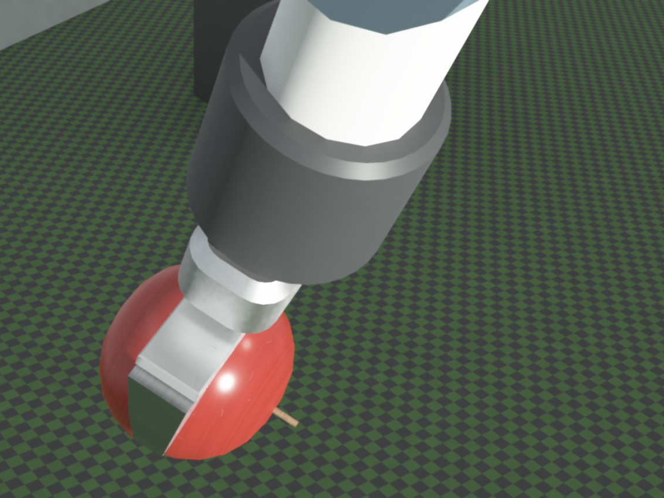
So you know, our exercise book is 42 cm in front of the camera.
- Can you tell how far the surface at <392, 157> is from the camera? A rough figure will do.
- about 28 cm
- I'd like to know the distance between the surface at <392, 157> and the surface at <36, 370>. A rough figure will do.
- about 205 cm
